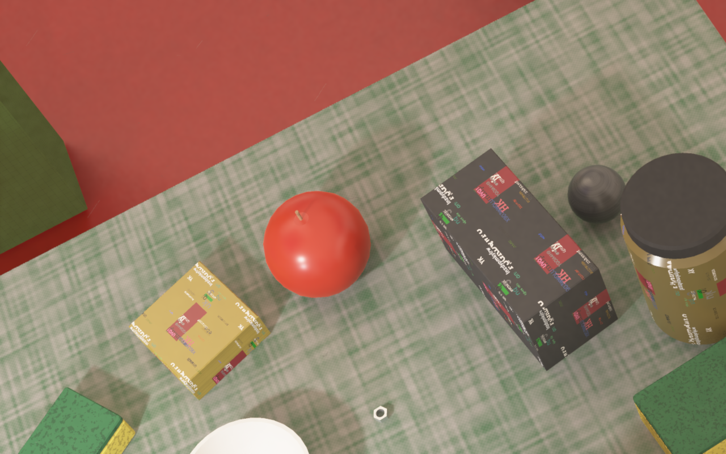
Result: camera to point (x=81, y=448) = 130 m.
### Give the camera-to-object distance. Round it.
I think there's been a mix-up: it looks like 132 cm, not 130 m.

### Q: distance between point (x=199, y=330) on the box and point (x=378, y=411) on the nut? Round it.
15 cm

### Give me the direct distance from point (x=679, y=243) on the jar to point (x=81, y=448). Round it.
47 cm

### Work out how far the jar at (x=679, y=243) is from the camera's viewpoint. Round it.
114 cm

